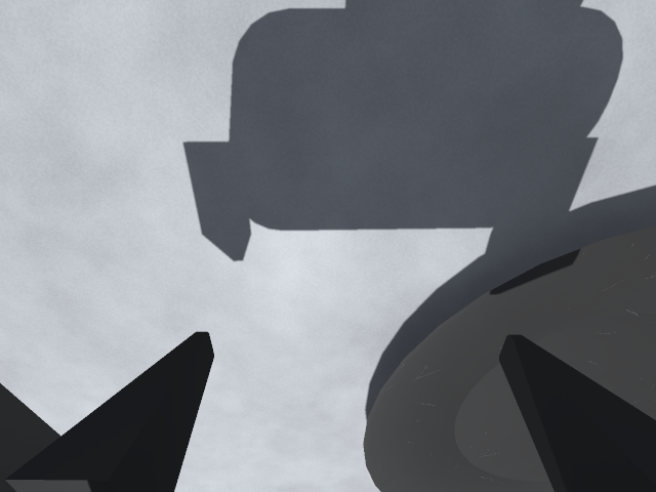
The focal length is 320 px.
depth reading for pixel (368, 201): 124 mm
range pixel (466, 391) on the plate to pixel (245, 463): 152 mm
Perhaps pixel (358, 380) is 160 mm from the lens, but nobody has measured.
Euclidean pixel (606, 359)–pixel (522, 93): 146 mm
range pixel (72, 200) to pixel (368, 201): 114 mm
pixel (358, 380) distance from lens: 174 mm
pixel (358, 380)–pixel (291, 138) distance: 131 mm
